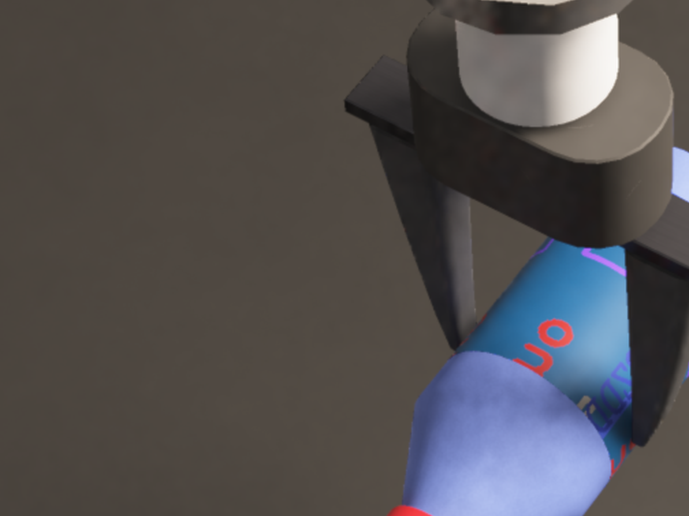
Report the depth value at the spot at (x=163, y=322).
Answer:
124.4 cm, roughly.
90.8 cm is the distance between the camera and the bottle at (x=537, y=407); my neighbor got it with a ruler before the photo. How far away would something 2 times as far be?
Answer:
It works out to 181.6 cm.
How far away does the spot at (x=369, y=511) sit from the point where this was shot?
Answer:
The camera is 118.9 cm from the spot at (x=369, y=511).
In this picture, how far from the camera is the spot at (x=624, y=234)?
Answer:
83.9 cm from the camera.
